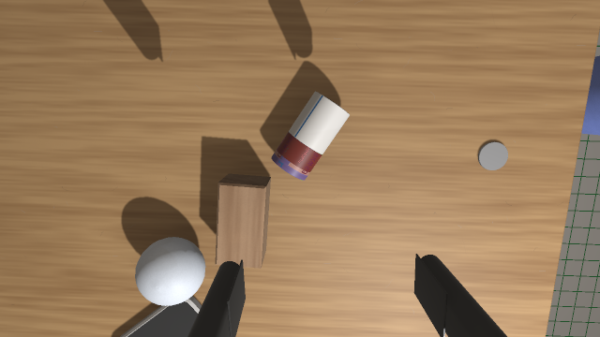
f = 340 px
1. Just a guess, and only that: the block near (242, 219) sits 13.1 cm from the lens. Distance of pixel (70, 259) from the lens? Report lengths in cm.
24.3 centimeters
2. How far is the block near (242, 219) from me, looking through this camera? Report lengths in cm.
20.4 centimeters
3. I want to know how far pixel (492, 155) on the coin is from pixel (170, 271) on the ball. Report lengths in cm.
21.8 centimeters
